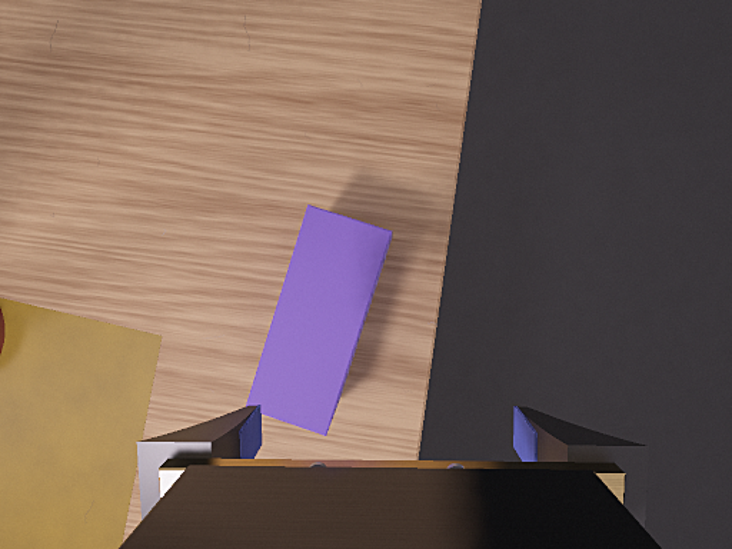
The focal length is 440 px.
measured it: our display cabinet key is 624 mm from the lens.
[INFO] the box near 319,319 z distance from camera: 244 mm.
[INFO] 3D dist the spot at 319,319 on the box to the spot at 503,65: 1187 mm.
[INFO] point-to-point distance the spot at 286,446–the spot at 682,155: 1322 mm.
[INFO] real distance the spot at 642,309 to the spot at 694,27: 755 mm.
